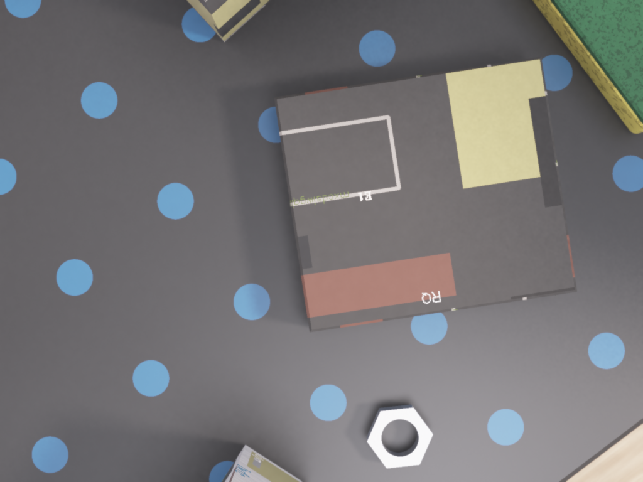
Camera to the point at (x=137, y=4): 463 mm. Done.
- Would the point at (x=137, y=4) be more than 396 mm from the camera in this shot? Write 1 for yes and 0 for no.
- 1
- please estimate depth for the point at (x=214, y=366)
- 462 mm
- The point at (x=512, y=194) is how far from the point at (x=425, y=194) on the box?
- 28 mm
